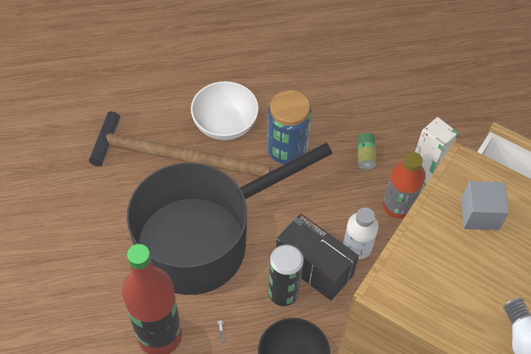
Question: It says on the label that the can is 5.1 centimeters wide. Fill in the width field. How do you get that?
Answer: Actual size ≈ 5.1 cm (from the question)
So the width is 5.1 cm.
